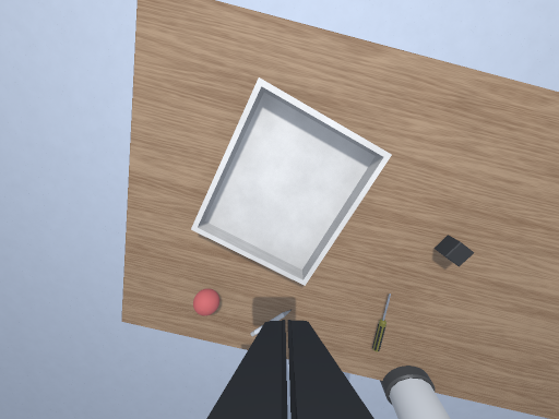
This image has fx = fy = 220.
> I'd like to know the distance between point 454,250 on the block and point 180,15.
Between point 454,250 on the block and point 180,15, the distance is 49.1 cm.
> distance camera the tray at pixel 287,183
The camera sees the tray at pixel 287,183 at a depth of 33.4 cm.
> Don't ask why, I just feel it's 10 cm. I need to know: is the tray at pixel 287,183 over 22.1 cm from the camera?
Yes
